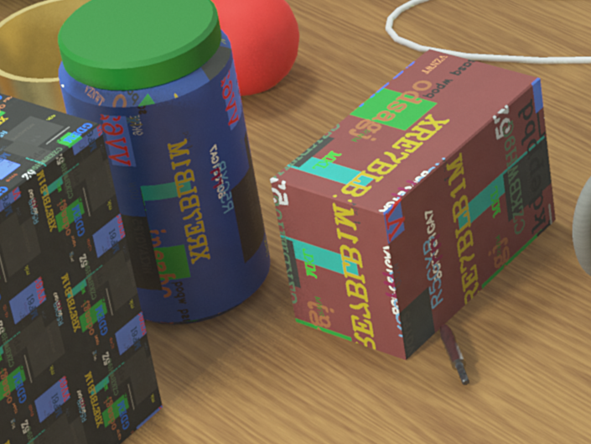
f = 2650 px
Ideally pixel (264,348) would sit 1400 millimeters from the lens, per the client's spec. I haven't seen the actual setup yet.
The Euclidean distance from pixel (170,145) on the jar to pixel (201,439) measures 132 millimeters.
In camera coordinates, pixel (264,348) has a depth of 1226 millimeters.
